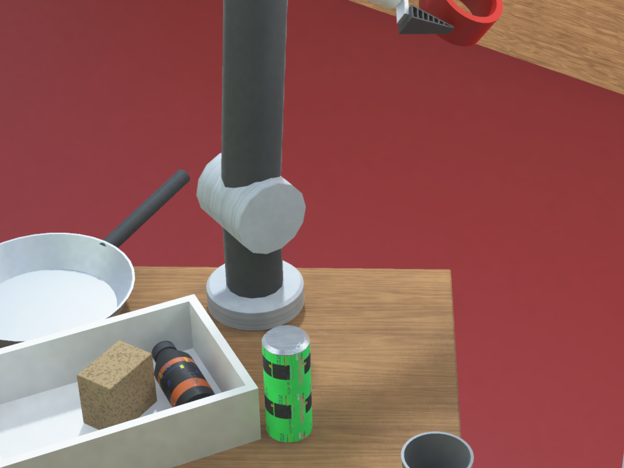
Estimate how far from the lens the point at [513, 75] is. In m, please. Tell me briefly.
About 4.26 metres.
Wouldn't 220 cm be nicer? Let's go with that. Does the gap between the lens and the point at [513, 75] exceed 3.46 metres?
Yes.
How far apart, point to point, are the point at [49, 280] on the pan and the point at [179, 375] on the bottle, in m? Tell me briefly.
Just about 0.33 metres.
